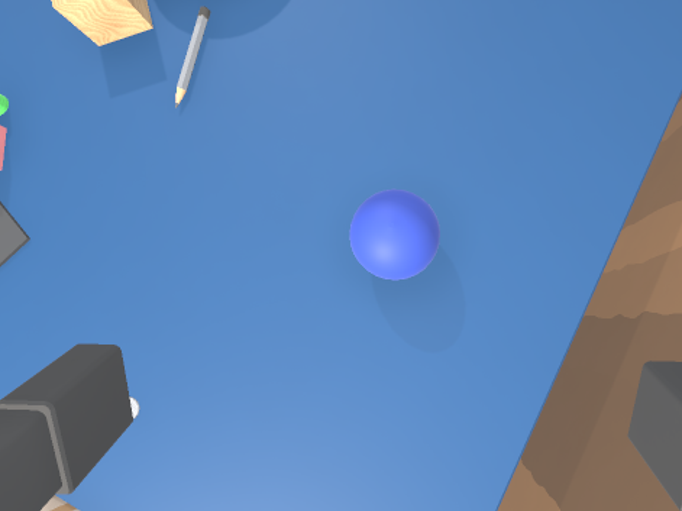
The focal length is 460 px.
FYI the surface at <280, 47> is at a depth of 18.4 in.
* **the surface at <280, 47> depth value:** 18.4 in
